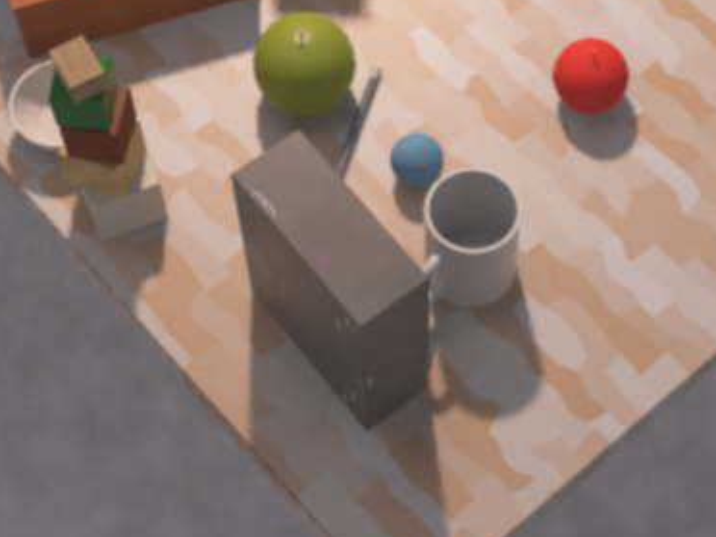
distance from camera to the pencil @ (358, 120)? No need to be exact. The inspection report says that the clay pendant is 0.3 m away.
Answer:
1.5 m
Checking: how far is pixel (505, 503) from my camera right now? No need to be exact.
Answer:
1.4 m
